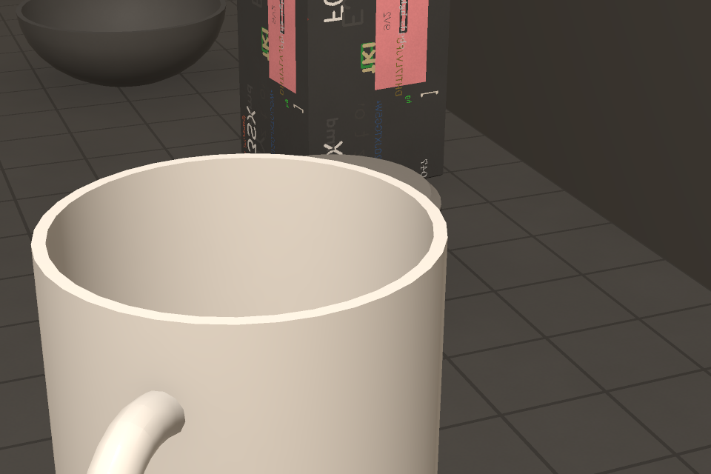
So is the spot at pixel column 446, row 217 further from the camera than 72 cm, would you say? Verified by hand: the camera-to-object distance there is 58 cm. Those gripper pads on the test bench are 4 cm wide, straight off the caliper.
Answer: No
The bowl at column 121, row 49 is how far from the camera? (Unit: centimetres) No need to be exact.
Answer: The depth is 71 cm.
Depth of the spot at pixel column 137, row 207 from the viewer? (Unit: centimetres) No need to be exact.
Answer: That's 32 cm.
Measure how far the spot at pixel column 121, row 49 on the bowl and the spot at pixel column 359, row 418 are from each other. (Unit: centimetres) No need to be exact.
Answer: Straight line: 48 cm.
